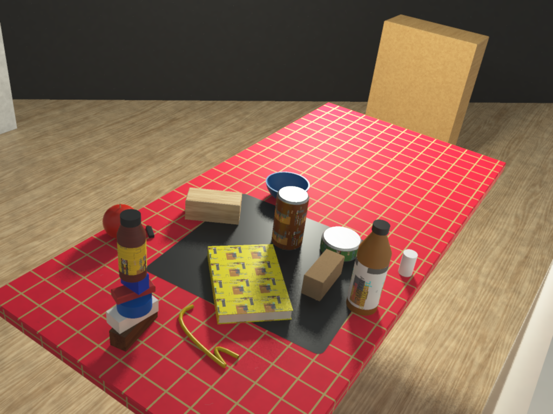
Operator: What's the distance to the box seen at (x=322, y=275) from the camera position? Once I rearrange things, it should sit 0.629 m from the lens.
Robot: Approximately 1.054 m.
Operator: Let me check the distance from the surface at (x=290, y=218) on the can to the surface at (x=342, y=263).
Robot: Approximately 0.137 m.
